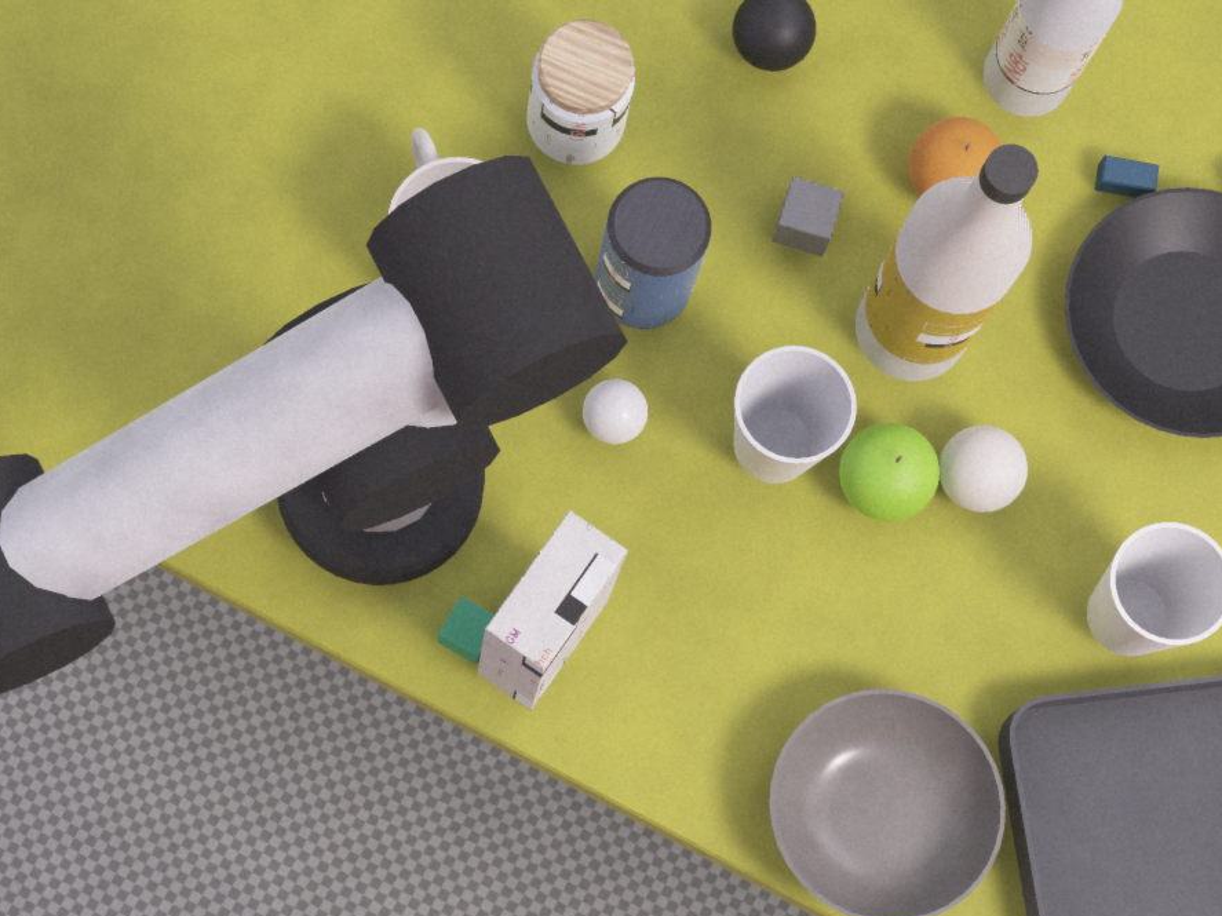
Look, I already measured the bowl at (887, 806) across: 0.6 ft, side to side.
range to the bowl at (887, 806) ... 7 ft.
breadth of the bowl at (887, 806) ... 0.6 ft.
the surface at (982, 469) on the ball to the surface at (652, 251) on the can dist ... 1 ft.
